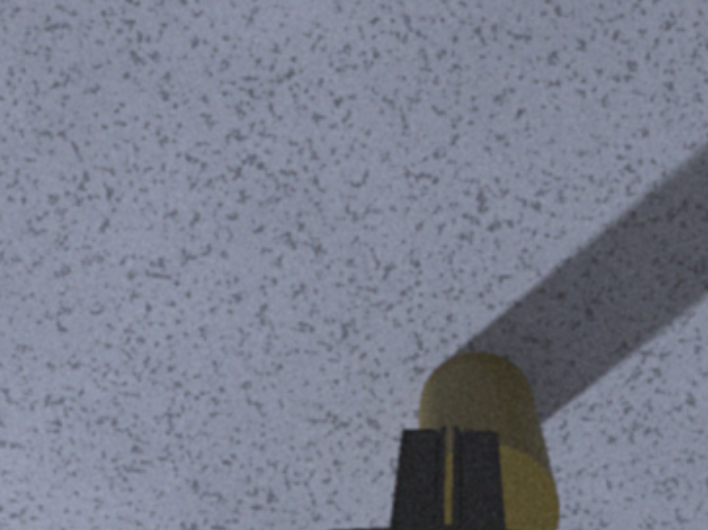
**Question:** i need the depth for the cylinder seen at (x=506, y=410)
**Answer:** roughly 19.7 cm

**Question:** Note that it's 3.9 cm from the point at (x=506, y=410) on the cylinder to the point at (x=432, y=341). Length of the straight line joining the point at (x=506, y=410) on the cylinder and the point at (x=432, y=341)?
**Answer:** 3.9 cm

